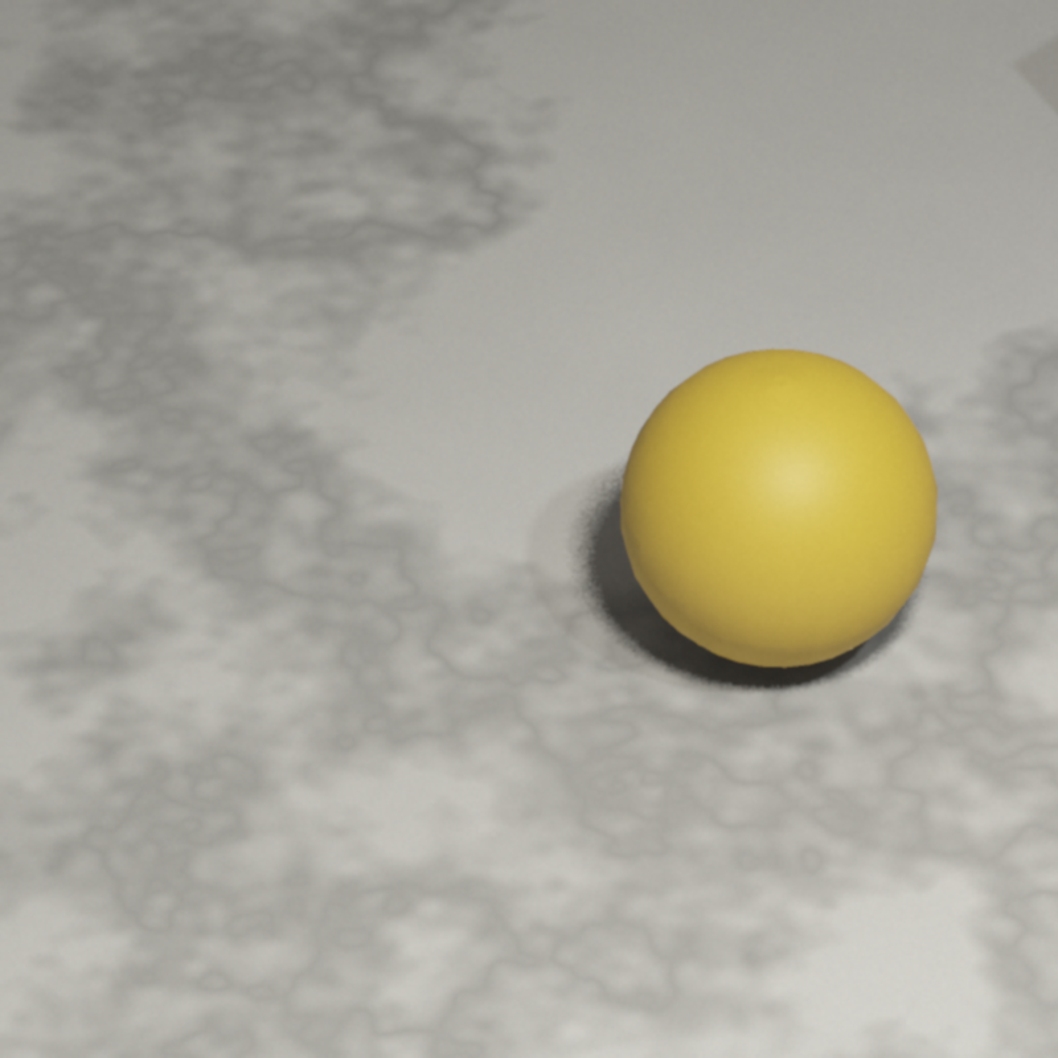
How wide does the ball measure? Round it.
7 cm.
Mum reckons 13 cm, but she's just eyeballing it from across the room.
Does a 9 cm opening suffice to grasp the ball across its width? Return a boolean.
True
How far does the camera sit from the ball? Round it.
104 cm.
